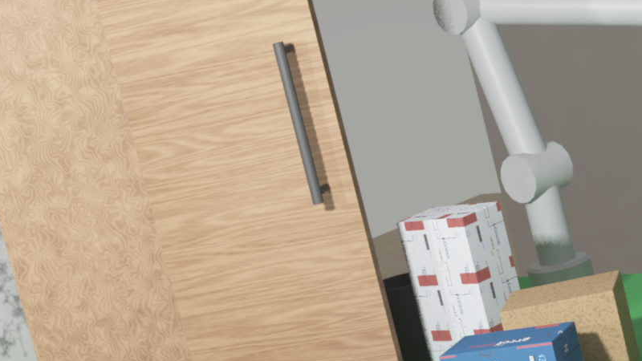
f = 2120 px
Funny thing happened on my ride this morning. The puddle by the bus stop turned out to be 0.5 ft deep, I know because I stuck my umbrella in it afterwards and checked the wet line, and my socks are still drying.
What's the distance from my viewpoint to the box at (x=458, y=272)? 7.1 ft.
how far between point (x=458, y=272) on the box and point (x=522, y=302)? 0.4 ft.
